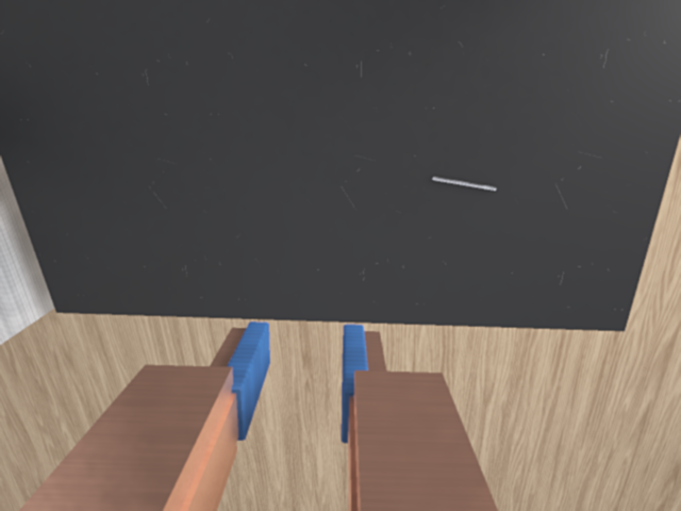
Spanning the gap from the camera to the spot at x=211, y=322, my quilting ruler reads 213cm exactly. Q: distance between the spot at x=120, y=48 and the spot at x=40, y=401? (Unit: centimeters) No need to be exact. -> 280cm
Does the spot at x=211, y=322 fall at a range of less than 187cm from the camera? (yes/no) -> No
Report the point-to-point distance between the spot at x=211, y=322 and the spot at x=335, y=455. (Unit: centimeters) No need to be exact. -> 109cm
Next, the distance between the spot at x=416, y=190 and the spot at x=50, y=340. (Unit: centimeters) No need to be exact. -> I get 254cm.
